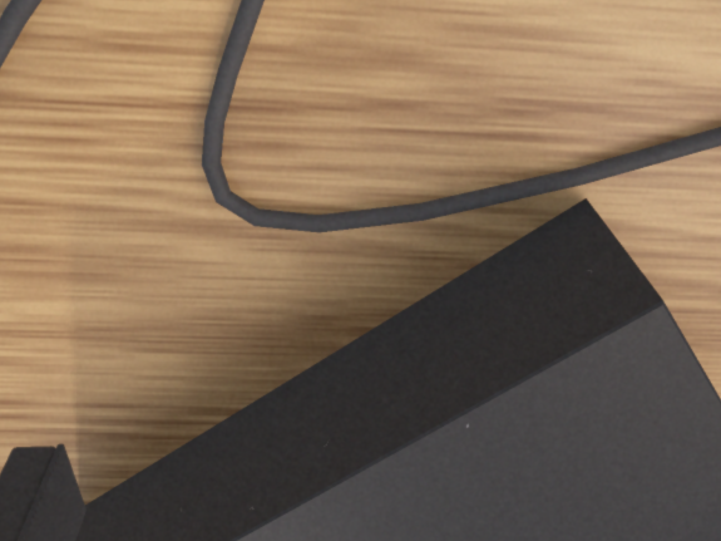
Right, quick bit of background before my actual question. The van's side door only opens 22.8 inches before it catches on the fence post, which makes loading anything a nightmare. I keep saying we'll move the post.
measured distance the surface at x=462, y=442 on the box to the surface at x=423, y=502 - 1.1 inches
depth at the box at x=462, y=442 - 8.4 inches
